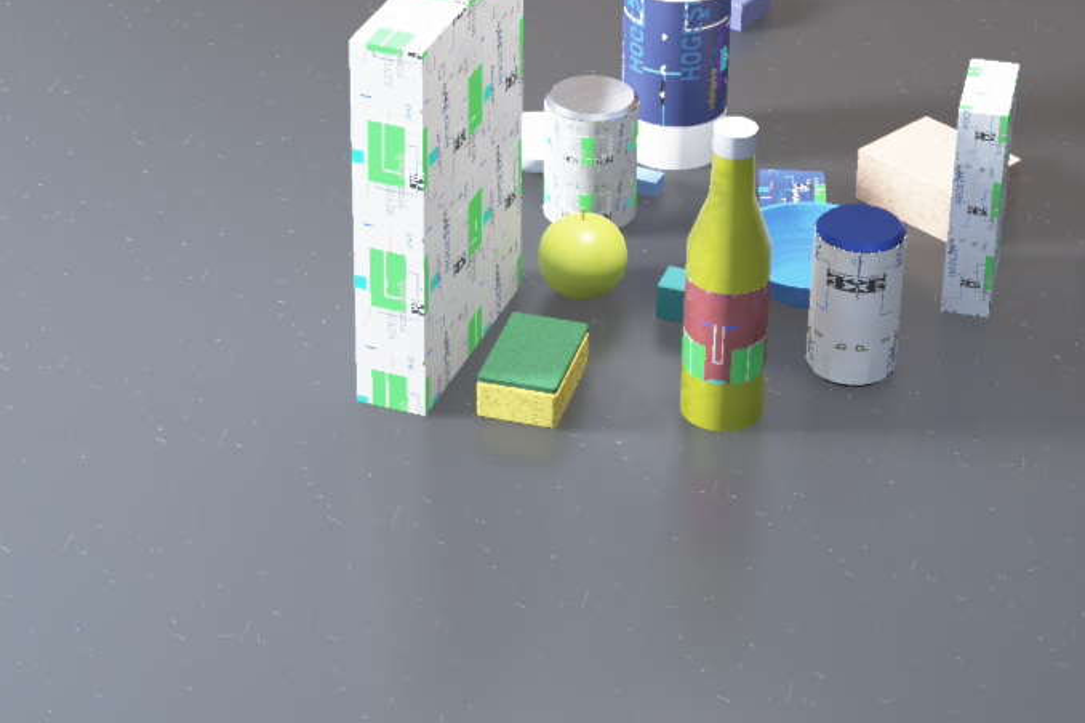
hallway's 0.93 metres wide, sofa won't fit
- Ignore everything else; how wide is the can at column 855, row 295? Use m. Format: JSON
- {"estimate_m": 0.07}
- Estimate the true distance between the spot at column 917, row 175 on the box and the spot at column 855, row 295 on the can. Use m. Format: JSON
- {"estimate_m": 0.25}
